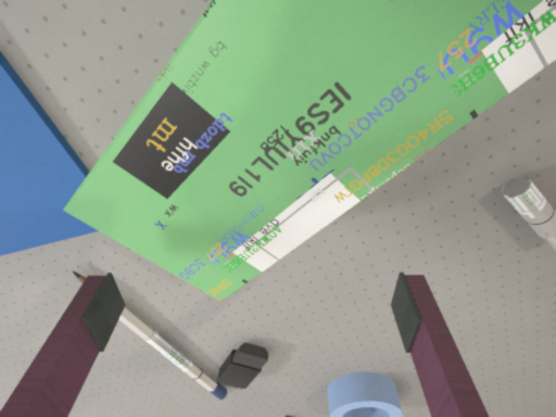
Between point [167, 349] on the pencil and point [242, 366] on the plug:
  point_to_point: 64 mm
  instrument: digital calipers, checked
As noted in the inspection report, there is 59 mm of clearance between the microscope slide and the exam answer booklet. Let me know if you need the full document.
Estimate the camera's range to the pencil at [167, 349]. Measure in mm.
278
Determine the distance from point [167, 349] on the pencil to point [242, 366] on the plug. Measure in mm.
64
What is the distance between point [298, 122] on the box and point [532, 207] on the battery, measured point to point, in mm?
144
